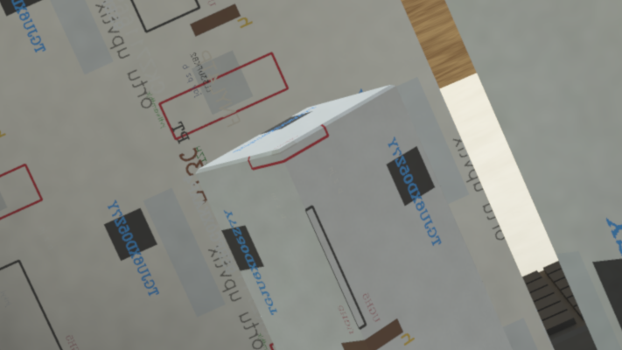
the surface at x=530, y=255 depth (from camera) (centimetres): 118.7
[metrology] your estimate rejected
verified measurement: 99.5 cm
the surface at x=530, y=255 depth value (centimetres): 99.5
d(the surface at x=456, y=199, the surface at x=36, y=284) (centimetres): 12.9
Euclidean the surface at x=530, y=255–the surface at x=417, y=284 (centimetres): 51.9
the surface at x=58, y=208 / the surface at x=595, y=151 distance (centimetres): 20.1
